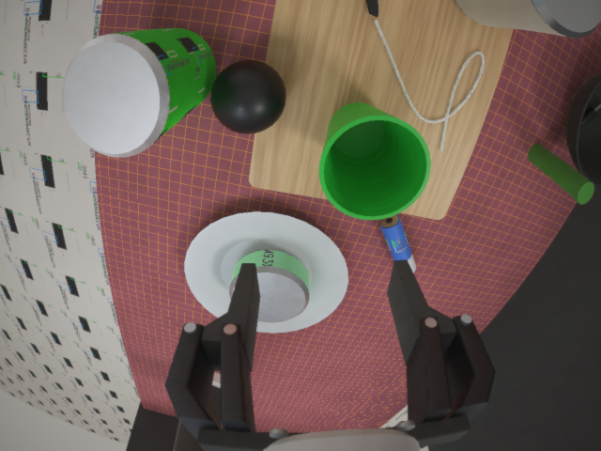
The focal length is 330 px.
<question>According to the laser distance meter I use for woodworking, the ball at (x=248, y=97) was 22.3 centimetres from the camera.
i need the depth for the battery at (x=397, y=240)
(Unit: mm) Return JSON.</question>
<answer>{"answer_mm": 341}</answer>
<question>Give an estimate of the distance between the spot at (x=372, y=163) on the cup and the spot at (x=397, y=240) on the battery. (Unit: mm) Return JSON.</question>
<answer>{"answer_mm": 95}</answer>
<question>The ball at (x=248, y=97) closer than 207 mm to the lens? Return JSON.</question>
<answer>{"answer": false}</answer>
